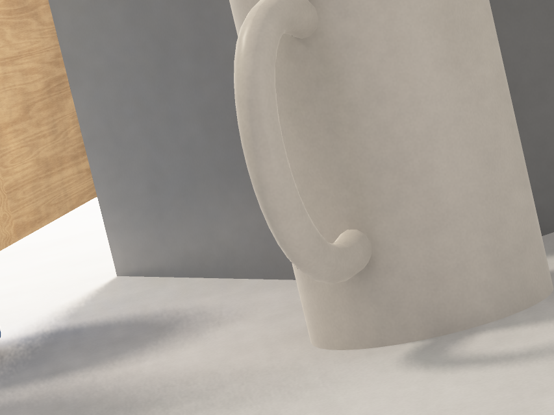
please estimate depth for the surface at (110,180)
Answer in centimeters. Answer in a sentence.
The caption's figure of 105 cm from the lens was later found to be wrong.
The camera sees the surface at (110,180) at a depth of 76 cm.
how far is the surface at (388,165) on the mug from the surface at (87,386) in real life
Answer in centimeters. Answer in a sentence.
As the crow flies, the surface at (388,165) on the mug to the surface at (87,386) is 11 cm.
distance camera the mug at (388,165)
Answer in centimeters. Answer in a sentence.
The range from the camera to the mug at (388,165) is 50 cm.
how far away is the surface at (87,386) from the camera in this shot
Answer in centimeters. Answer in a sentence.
The surface at (87,386) has a depth from the camera of 55 cm.
